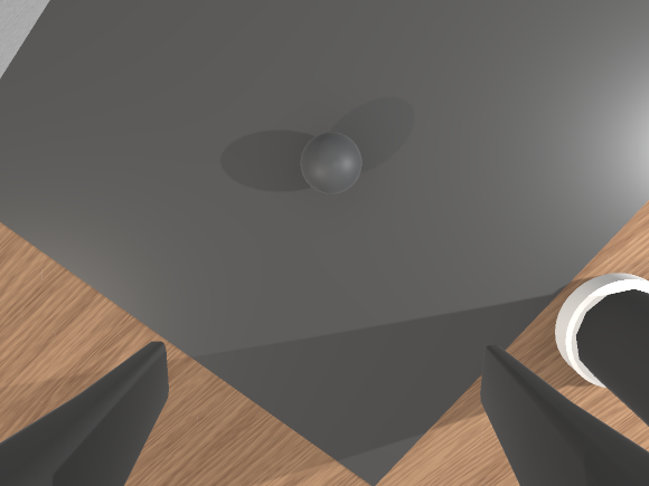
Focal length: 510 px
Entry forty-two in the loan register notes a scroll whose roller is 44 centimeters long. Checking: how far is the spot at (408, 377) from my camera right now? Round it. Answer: ~42 centimeters
